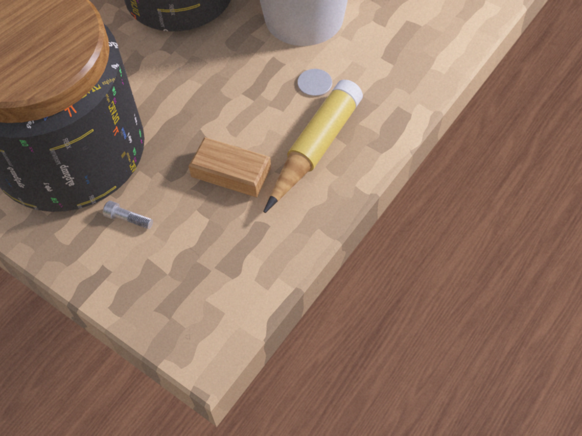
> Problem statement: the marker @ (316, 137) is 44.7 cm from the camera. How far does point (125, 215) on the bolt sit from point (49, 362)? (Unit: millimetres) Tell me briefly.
I get 779 millimetres.
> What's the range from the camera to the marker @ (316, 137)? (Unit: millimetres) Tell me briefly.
Using the given value, 447 millimetres.
